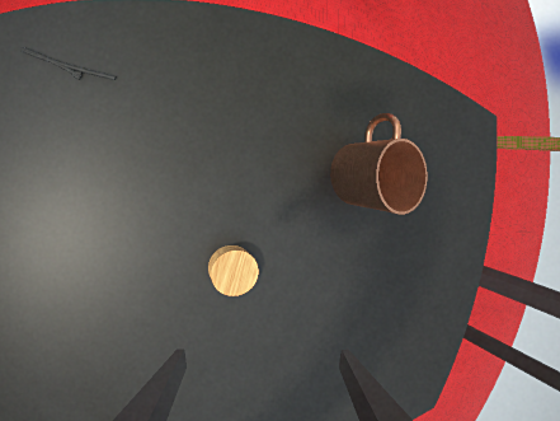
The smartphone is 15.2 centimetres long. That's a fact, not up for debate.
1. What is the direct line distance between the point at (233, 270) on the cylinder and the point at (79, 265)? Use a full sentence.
Taking depth into account, the point at (233, 270) on the cylinder and the point at (79, 265) are 18.5 centimetres apart.
